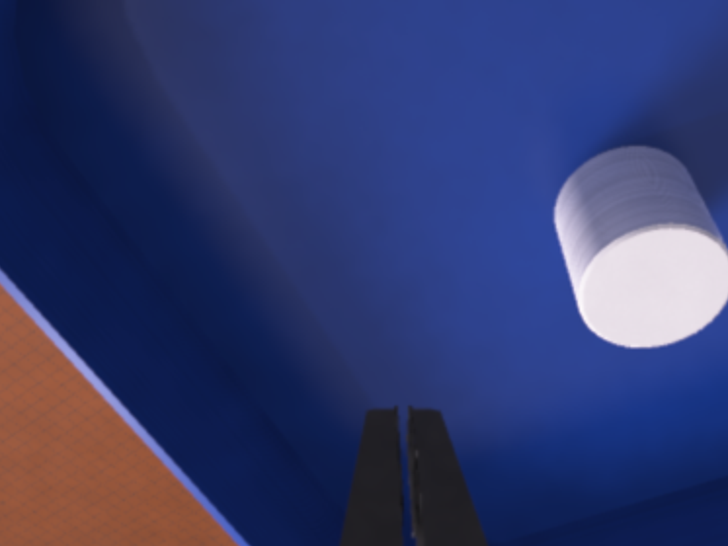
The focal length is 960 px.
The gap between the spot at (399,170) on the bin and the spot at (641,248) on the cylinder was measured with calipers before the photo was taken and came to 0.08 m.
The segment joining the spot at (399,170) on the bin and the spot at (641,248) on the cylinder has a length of 0.08 m.
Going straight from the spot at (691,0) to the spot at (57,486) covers 1.32 m.
